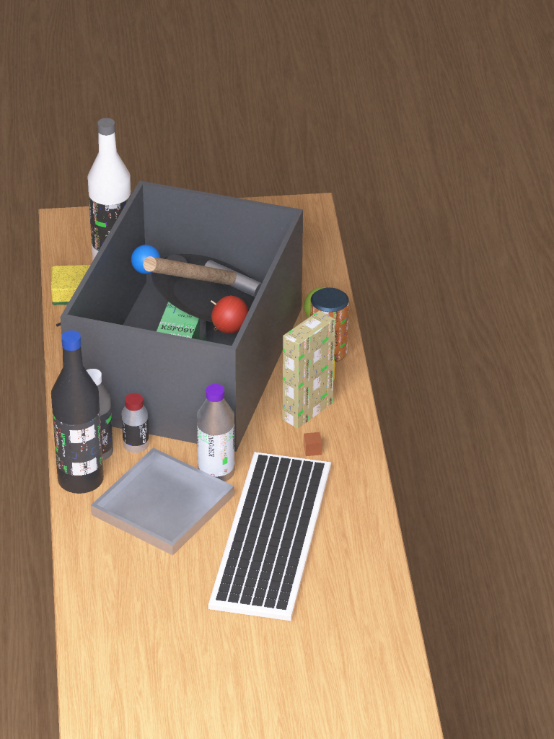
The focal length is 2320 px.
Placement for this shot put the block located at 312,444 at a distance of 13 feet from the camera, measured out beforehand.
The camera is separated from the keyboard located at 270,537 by 12 feet.
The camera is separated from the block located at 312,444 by 13 feet.
